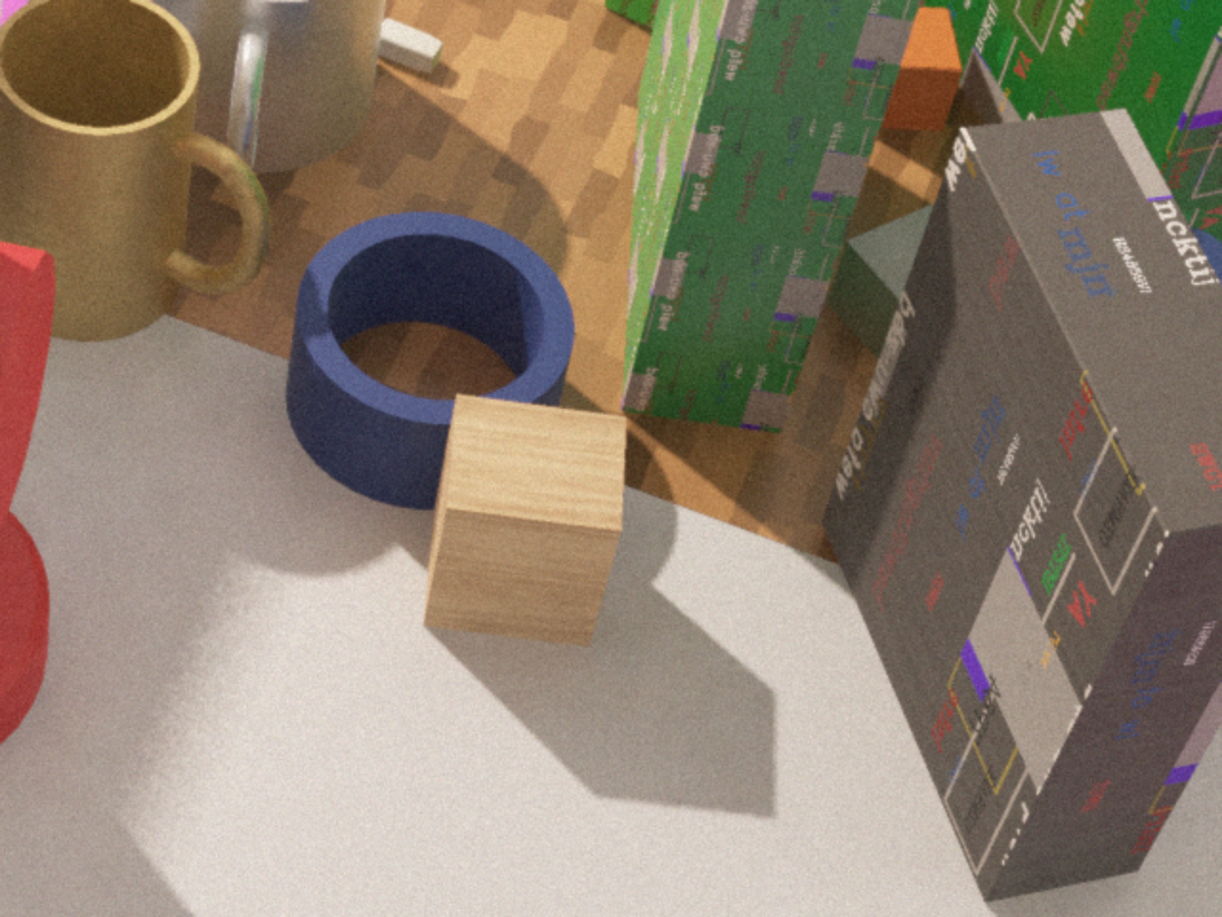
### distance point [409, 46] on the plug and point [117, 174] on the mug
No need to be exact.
~20 centimetres

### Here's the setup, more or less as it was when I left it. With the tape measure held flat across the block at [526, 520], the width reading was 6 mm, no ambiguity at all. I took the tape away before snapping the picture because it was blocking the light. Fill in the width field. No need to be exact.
It looks closer to 6 centimetres, so I'd double-check that 6 mm.

